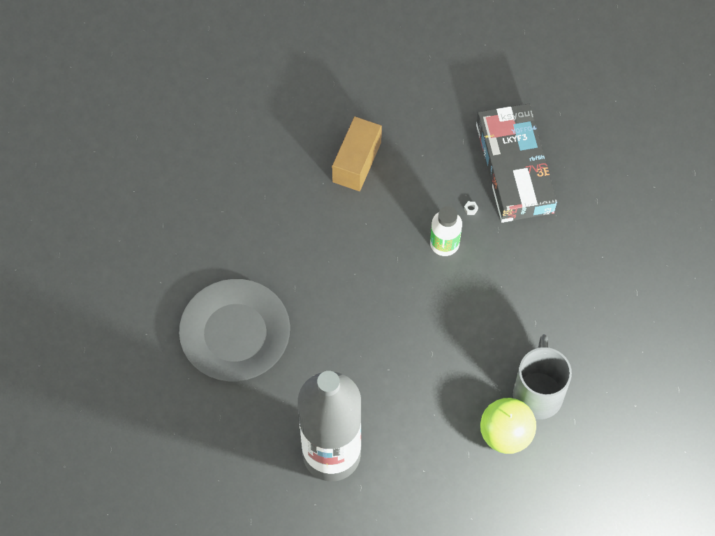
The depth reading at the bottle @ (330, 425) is 213 centimetres.
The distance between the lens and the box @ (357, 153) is 252 centimetres.
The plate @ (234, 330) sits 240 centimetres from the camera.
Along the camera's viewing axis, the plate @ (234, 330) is 240 centimetres out.
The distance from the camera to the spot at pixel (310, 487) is 230 centimetres.
